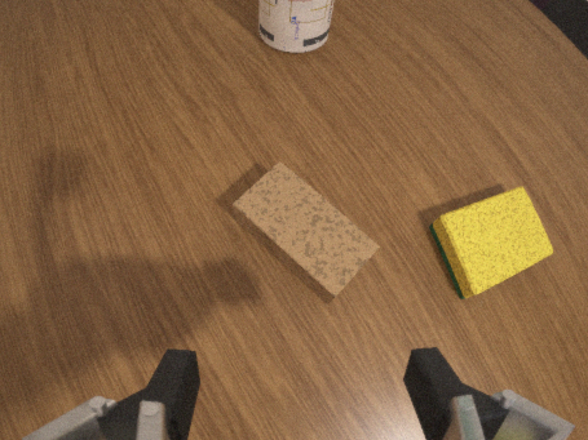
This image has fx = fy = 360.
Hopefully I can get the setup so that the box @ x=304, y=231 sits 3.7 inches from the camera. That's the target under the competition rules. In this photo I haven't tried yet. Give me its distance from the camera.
9.5 inches
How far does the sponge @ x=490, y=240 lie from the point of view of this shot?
10.2 inches
